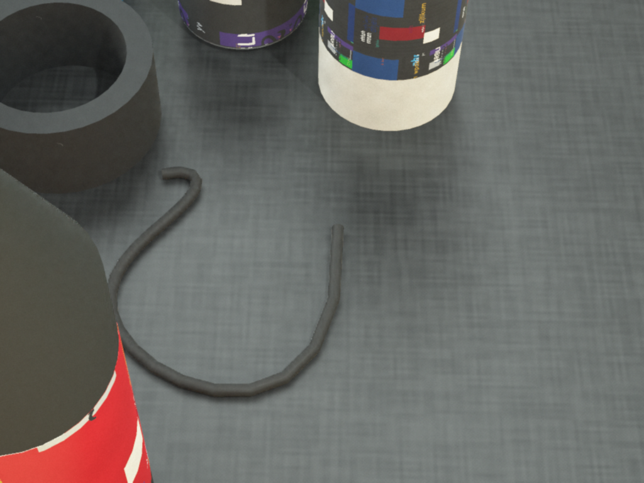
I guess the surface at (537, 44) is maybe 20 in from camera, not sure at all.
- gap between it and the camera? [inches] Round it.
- Around 28 in.
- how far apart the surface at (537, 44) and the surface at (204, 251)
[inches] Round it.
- ~9 in
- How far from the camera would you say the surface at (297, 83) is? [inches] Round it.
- Approximately 27 in.
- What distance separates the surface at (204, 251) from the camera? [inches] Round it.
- That's 24 in.
